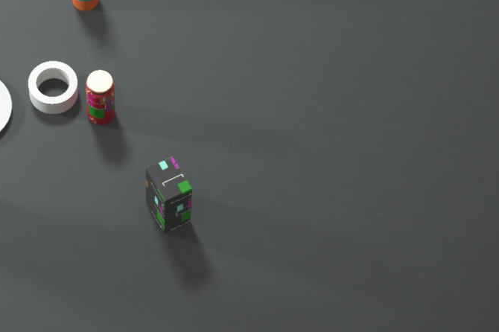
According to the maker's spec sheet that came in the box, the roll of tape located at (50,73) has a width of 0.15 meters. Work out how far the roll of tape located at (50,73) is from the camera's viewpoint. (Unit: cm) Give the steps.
Actual size = 15.0 cm (given)
Opposite edges: (29, 88), (77, 86)
Apparent size = √((77 - 29)² + (88 - 86)²) = 48 px
Focal length ≈ 2000 px
Depth = focal length · actual size / apparent size = 2000 · 15.0 / 48 = 625.0 cm
